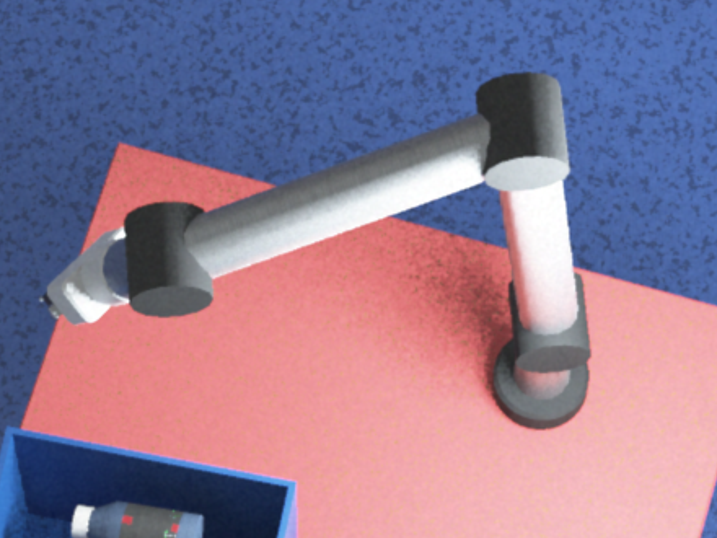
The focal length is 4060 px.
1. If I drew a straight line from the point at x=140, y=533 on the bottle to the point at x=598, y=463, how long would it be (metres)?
0.48
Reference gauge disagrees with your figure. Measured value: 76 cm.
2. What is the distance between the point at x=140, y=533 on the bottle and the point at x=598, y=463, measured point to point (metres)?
0.76
